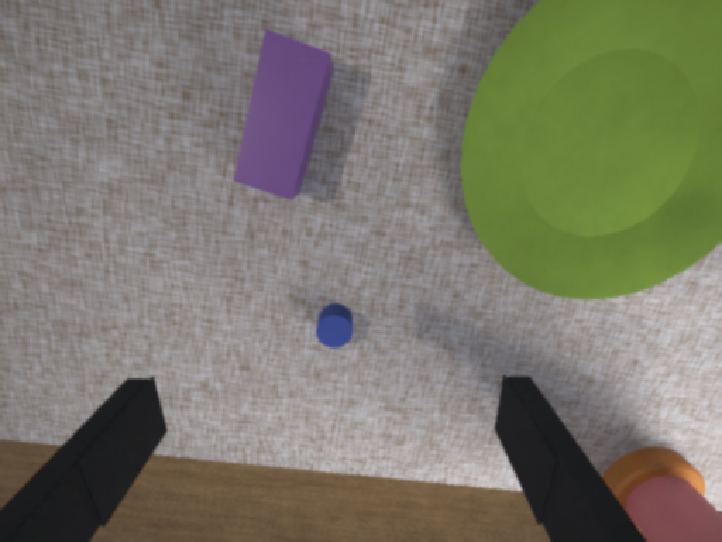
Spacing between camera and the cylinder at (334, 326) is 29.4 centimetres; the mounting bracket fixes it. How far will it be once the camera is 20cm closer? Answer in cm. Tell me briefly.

That comes to 9.4cm.

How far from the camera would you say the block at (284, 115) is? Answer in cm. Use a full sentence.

The block at (284, 115) has a depth from the camera of 22.4cm.

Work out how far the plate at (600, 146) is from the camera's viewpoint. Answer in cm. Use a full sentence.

The distance between the lens and the plate at (600, 146) is 27.1cm.

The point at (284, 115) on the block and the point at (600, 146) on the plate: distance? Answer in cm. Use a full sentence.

Measured point to point, the point at (284, 115) on the block and the point at (600, 146) on the plate are 23.6cm apart.

